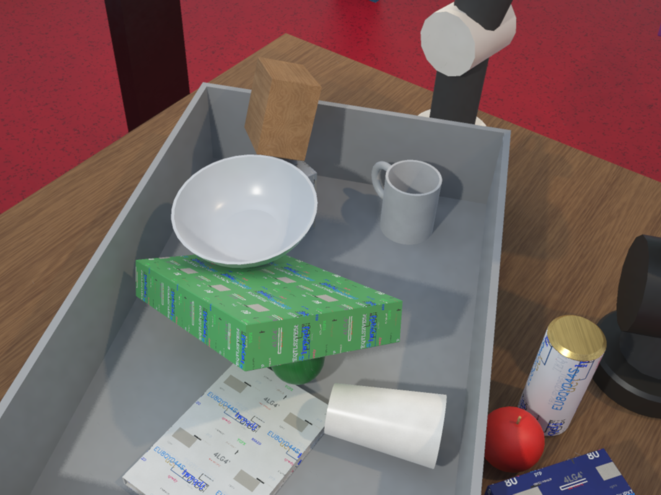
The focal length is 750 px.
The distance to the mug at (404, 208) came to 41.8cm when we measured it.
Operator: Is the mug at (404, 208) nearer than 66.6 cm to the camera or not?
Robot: yes
